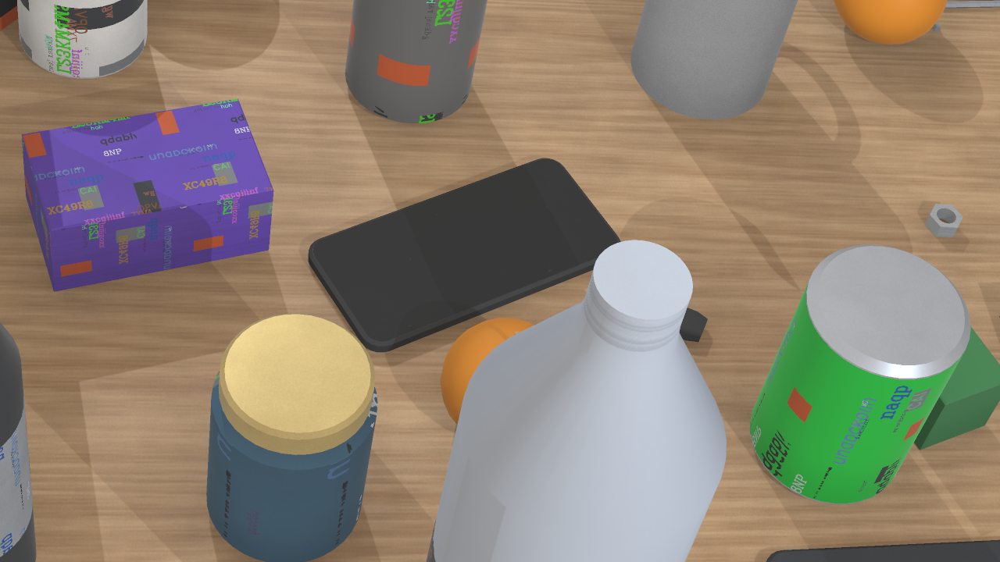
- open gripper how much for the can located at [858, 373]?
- 7.2 cm
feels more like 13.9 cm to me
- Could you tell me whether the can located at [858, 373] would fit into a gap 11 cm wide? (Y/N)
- Y
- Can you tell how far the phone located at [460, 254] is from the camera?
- 96.2 cm
